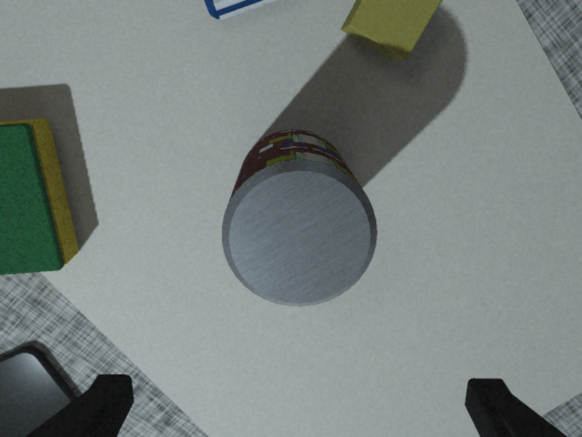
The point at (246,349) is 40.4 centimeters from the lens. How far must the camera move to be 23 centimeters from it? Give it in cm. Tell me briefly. That would be 17.4 centimeters.
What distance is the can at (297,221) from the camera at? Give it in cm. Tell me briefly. 24.1 centimeters from the camera.
